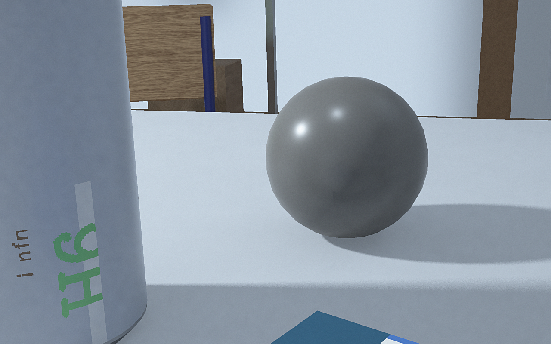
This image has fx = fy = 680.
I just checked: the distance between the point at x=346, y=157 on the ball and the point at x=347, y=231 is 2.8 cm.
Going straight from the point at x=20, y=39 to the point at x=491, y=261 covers 15.5 cm.
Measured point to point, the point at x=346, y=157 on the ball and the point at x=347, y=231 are 2.8 cm apart.
